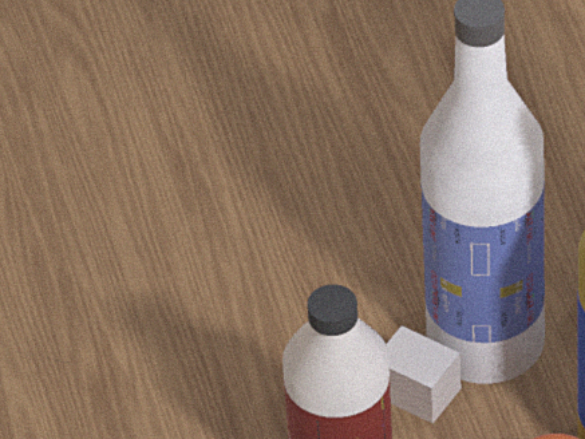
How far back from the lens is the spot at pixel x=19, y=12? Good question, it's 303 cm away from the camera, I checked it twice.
303 cm

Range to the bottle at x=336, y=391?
263 cm

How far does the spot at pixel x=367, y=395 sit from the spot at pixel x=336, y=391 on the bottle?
2 cm

